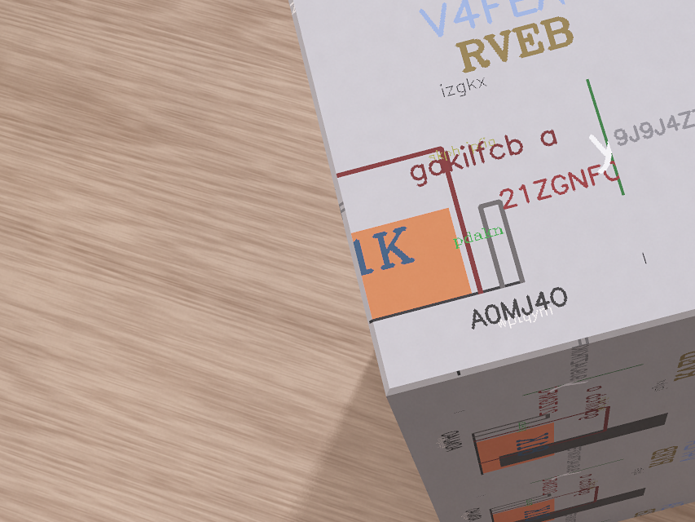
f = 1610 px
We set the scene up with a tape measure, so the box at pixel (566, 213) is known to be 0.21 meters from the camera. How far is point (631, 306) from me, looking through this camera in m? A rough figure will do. It's 0.21 meters away.
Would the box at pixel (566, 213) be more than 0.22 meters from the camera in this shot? no
